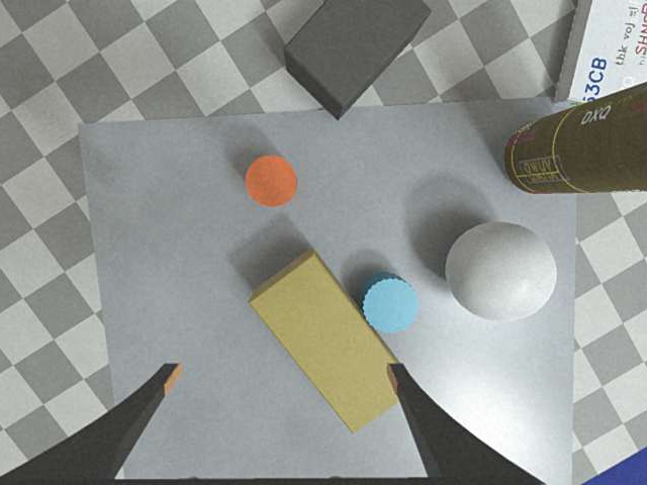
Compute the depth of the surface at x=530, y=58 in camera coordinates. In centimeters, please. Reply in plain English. Seen from the camera, the surface at x=530, y=58 lies at a depth of 27.5 cm.
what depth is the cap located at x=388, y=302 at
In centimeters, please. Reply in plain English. Relative to the camera, the cap located at x=388, y=302 sits at a depth of 26.5 cm.
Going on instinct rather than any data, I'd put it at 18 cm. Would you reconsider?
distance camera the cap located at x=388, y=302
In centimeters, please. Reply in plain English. The distance from the camera to the cap located at x=388, y=302 is 26.5 cm.
